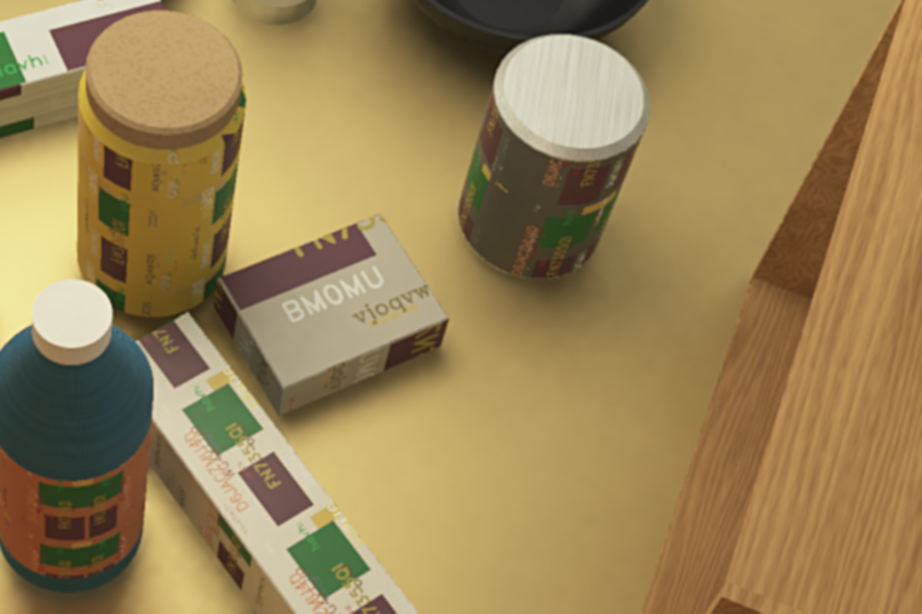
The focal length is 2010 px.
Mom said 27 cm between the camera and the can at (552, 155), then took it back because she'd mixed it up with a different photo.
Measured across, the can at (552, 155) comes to 7.1 cm.
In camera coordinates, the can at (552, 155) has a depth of 91.8 cm.
